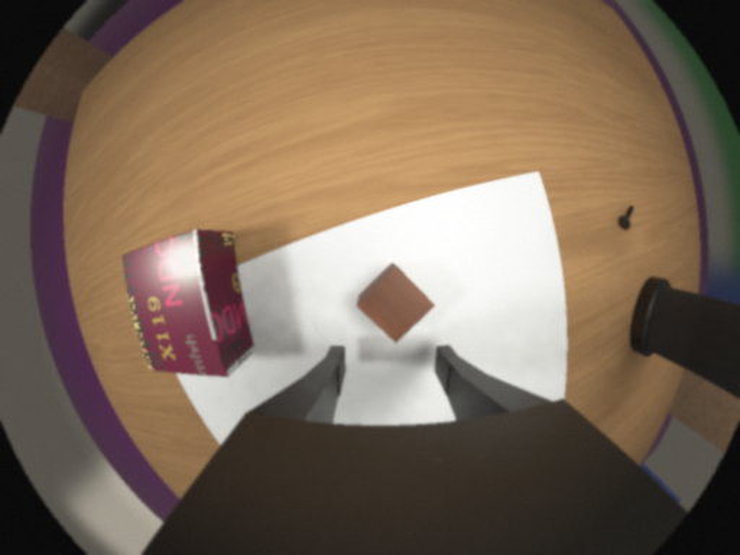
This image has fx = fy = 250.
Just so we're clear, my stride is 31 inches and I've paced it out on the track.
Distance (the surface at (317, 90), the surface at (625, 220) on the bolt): 10.5 inches
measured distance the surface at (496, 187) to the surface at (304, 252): 4.9 inches
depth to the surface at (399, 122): 5.2 inches
